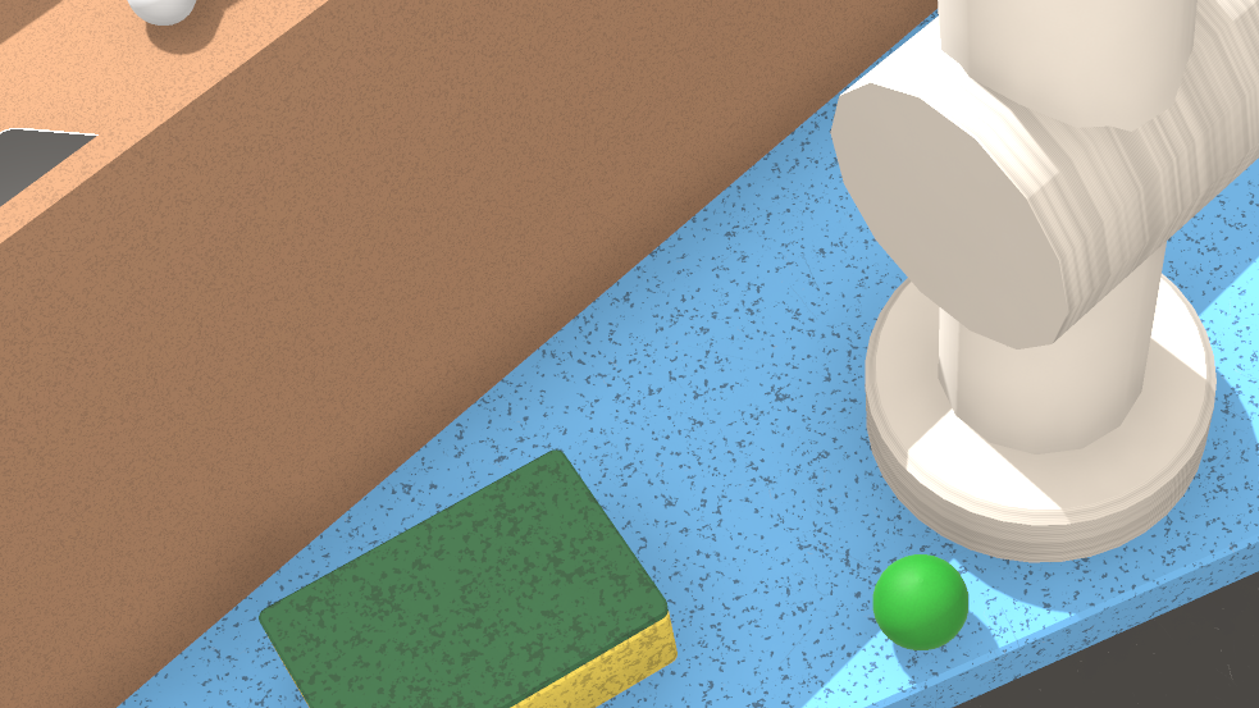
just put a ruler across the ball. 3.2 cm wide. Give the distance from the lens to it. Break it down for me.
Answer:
True size ~ 3.2 cm (as stated)
Endpoints: (872, 602), (968, 602)
Size in the image = 968 - 872 = 96 px
Focal length ~ 2240 px
Depth = focal length * true size / size in the image = 2240 * 3.2 / 96 = 74.7 cm
